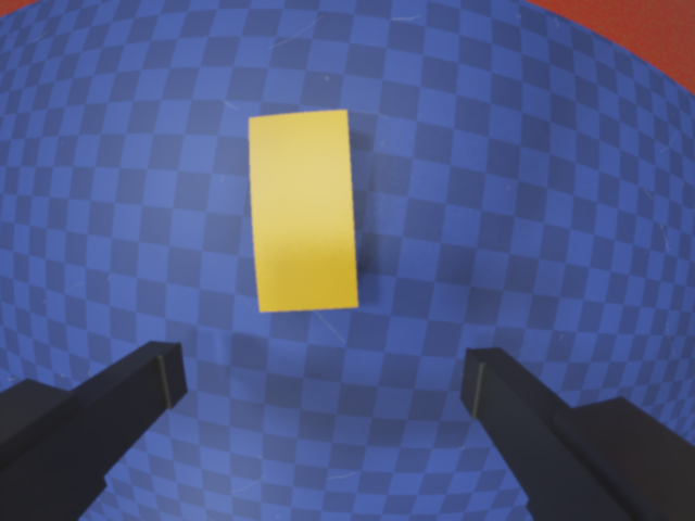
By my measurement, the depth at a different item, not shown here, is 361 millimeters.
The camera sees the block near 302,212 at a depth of 129 millimeters.
